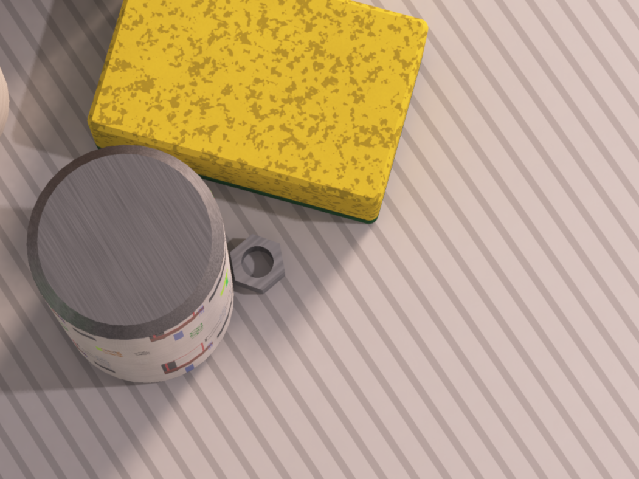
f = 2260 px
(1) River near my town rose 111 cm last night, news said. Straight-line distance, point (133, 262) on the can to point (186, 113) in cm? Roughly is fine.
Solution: 11
